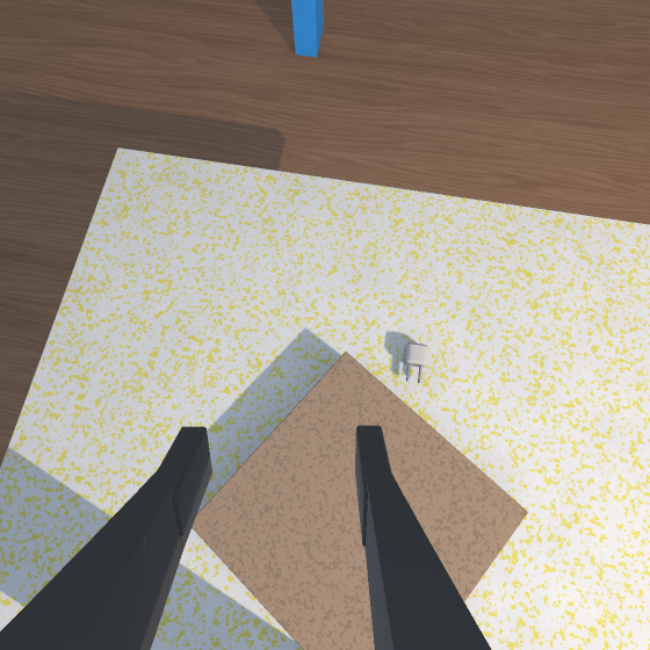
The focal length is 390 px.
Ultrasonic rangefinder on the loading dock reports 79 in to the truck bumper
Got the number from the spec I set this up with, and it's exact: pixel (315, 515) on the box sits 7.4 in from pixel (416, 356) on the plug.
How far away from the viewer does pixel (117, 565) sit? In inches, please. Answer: 3.1 in from the camera.
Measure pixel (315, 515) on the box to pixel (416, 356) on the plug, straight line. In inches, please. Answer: I get 7.4 in.
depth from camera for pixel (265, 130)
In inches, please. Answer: 56.1 in.
